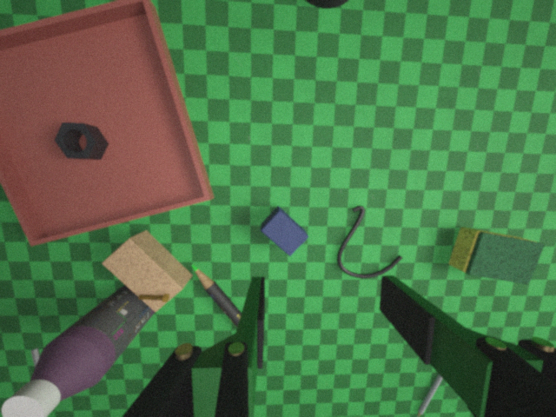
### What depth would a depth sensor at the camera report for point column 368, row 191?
288 mm

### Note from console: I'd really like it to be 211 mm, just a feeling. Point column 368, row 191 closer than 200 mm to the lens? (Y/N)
N

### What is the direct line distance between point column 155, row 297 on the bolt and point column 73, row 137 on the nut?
209 mm

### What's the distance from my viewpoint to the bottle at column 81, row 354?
193 mm

